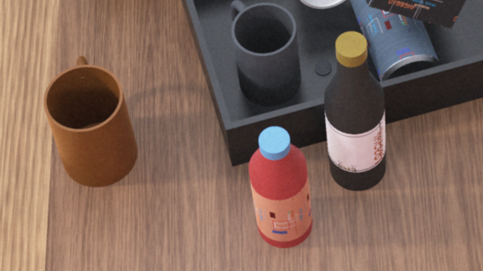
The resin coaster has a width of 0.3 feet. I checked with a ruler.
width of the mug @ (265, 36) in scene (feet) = 0.2
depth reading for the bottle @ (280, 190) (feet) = 5.5
